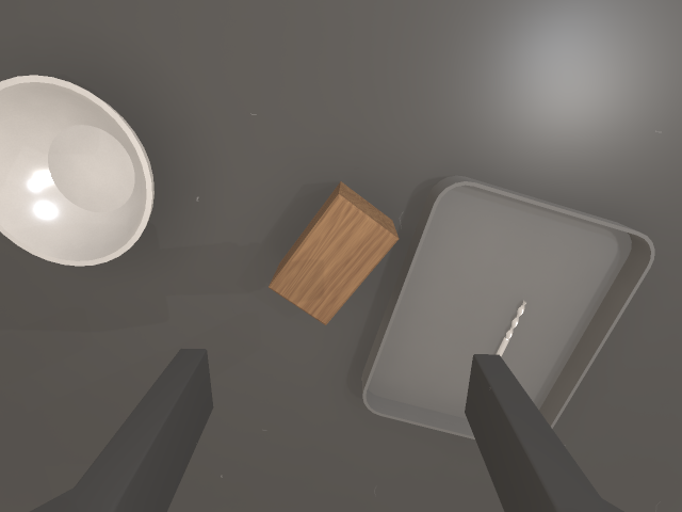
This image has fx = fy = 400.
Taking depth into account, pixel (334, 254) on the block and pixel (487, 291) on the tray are 109 millimetres apart.
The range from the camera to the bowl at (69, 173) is 234 millimetres.
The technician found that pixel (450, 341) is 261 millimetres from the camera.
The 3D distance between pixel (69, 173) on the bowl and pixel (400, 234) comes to 194 millimetres.
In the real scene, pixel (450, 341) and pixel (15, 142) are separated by 276 millimetres, point to point.
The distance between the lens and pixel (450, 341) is 261 millimetres.
